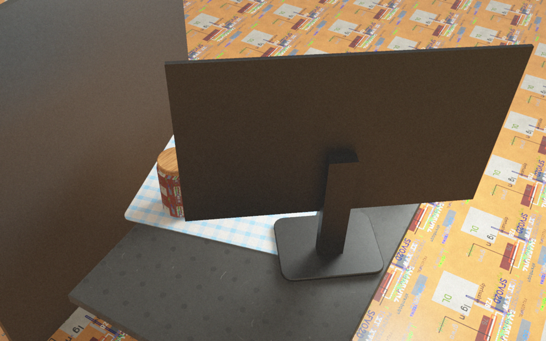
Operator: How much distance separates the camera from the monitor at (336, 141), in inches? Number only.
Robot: 39.7
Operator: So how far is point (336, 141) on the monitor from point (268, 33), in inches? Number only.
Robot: 85
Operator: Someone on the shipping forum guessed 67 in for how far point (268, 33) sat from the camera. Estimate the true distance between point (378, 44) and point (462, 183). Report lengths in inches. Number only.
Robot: 78.7
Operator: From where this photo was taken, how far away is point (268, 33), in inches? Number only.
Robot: 120
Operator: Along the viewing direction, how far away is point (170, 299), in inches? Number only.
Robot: 44.3
